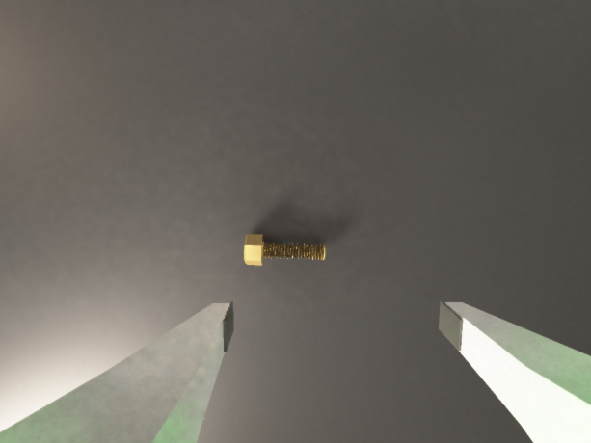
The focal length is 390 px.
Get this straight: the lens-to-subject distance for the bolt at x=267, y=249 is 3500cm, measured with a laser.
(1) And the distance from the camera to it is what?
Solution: That 3500cm doesn't fit this picture. I'd estimate 17.4cm.
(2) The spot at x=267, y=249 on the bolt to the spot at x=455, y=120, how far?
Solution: 10.3cm
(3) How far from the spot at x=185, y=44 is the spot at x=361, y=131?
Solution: 8.7cm
